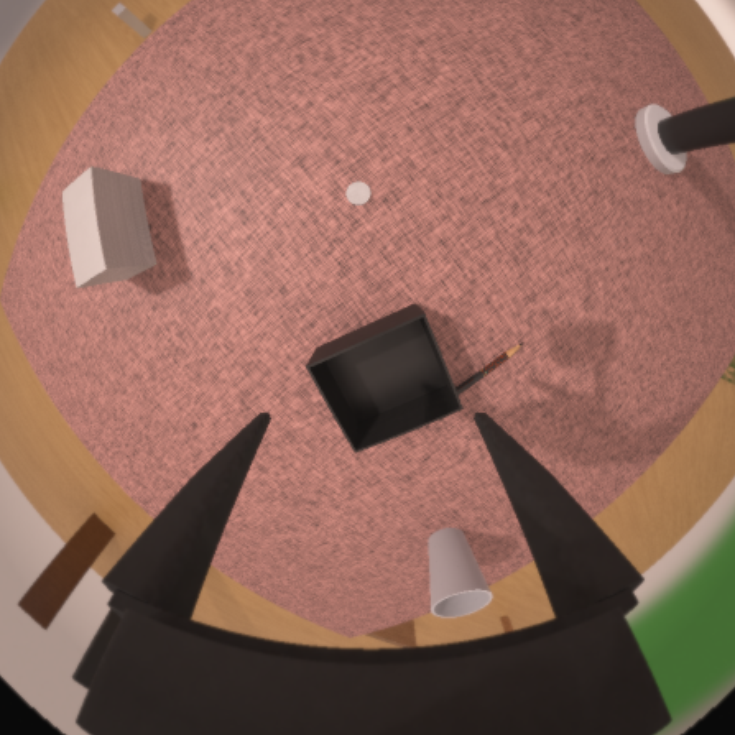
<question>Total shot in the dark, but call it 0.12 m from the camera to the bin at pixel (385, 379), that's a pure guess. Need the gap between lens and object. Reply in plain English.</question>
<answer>It's about 0.288 m away.</answer>
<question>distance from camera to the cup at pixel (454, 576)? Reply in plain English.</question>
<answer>Somewhere near 0.283 m.</answer>
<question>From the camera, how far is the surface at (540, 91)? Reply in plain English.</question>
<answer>I'd estimate 0.19 m.</answer>
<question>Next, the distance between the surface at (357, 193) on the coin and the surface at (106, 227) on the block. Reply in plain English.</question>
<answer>Roughly 0.223 m in a straight line.</answer>
